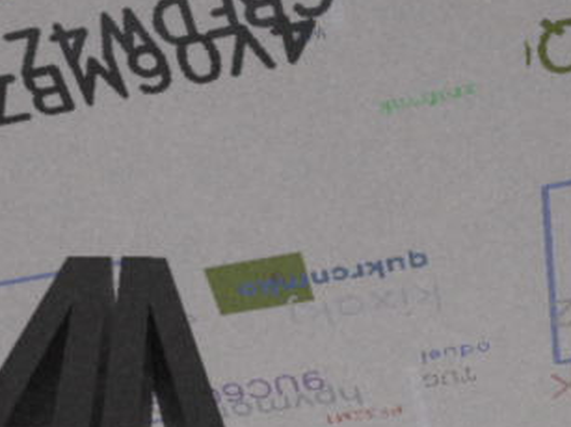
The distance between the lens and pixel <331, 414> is 16.8cm.
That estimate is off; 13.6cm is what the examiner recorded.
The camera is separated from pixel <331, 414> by 13.6cm.
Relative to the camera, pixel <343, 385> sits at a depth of 13.2cm.
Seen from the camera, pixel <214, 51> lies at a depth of 9.6cm.
